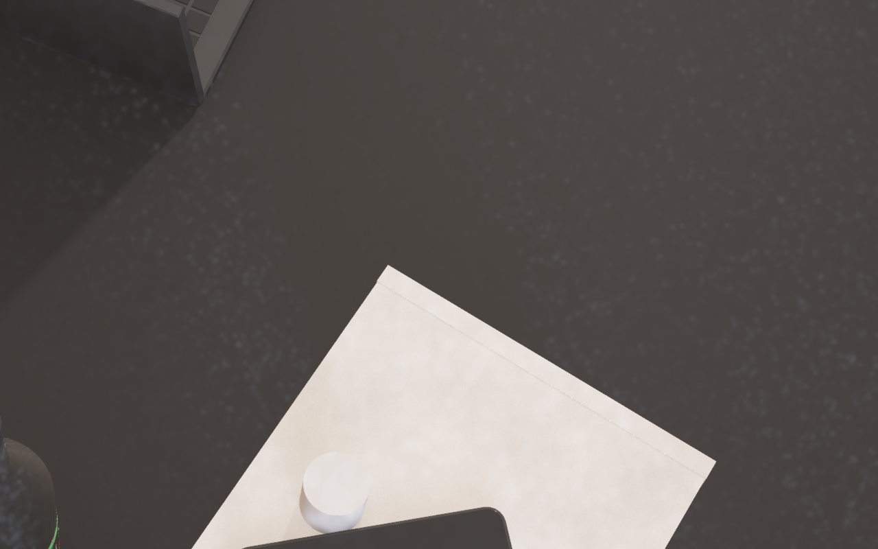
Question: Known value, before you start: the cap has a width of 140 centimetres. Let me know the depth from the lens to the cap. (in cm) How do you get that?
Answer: 140 centimetres can't be right, so I'll go by the picture.
Real size ≈ 3.4 cm
Opposite edges: (301, 486), (366, 499)
Apparent size = √((366 - 301)² + (499 - 486)²) = 66 px
Focal length ≈ 2130 px
Distance from the camera = focal length · real size / apparent size = 2130 · 3.4 / 66 = 109.7 cm
